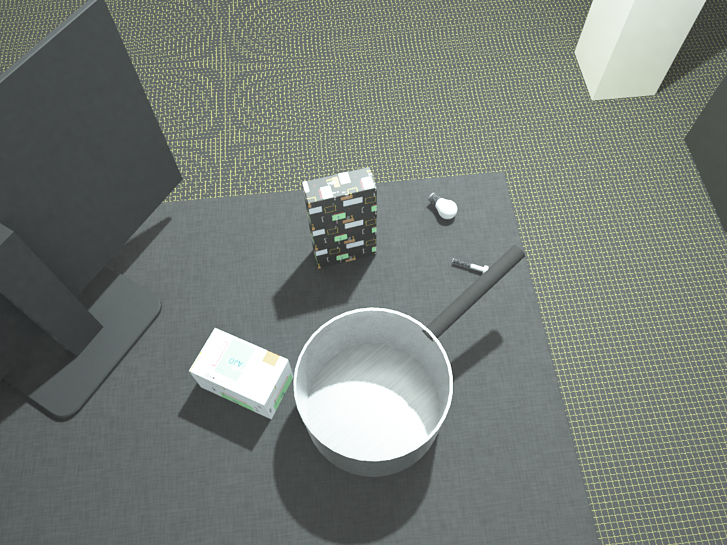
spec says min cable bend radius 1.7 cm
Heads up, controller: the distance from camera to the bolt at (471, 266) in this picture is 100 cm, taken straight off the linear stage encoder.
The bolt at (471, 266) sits 100 cm from the camera.
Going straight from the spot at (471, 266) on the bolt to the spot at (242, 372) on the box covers 39 cm.
